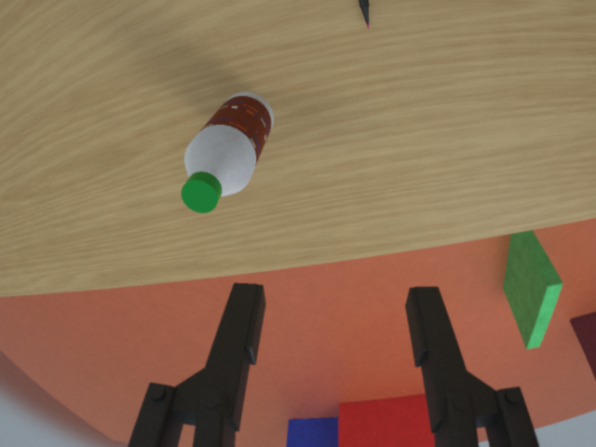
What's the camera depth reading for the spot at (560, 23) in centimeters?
Looks like 28 cm.
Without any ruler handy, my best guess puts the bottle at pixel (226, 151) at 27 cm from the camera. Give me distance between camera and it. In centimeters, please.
Roughly 29 cm.
